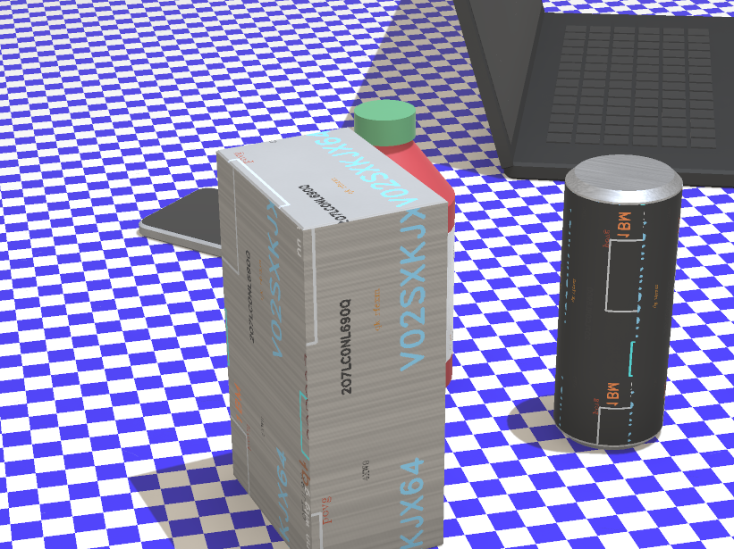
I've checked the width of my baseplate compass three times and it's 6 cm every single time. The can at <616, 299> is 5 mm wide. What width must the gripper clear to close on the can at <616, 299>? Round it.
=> I think there's been a mix-up: it looks like 5 cm, not 5 mm.
